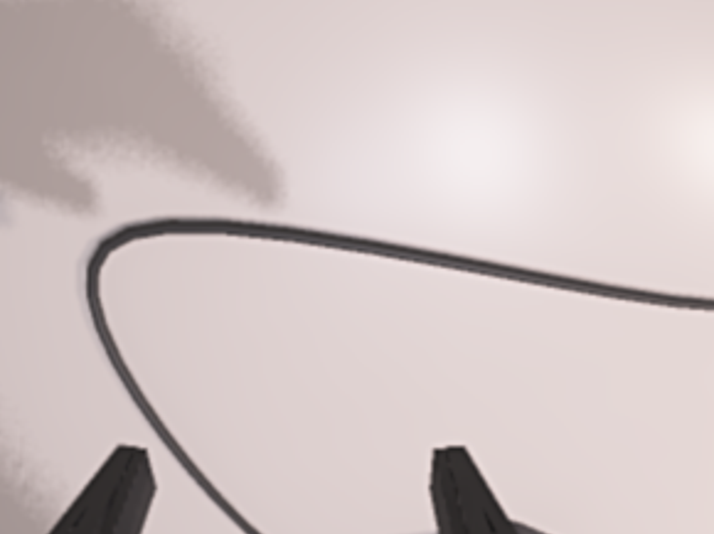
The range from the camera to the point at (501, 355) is 0.24 m.
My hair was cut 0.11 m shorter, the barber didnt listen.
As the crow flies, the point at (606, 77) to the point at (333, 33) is 0.1 m.
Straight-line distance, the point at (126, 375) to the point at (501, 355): 0.16 m.
